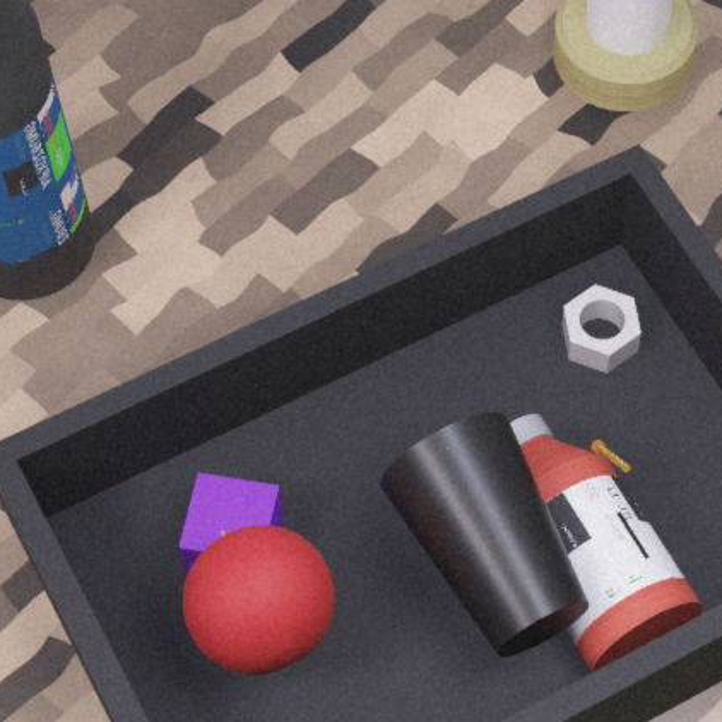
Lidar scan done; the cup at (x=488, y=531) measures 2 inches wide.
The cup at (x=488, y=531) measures 2 inches across.
